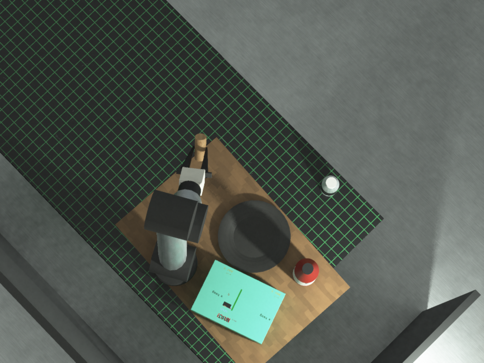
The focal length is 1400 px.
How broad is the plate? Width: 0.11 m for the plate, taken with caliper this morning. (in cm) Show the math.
True span = 11.0 cm, as given
Answer: 11.0 cm
